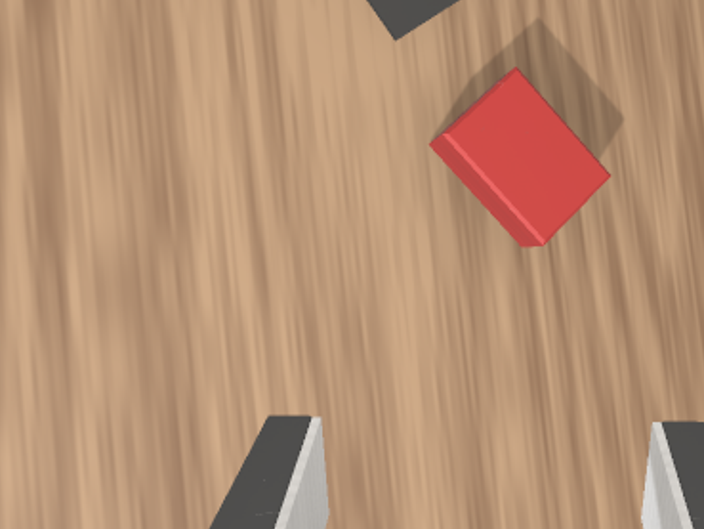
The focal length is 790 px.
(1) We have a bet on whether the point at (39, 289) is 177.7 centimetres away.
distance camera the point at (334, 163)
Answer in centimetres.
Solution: Roughly 29.5 centimetres from the viewpoint.
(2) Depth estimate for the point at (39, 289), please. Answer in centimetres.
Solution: 28.4 centimetres or so.
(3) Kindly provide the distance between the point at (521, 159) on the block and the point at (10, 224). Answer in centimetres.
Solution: Somewhere around 17.2 centimetres.
